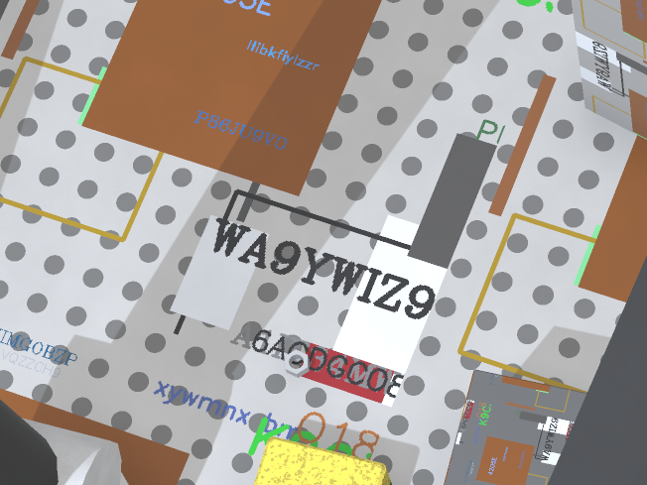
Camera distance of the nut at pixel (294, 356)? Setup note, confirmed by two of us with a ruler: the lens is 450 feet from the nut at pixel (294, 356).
That 450 feet doesn't fit this picture. I'd estimate 6.1 feet.
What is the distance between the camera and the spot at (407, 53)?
6.3 feet.
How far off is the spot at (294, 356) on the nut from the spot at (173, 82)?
Approximately 0.6 feet.
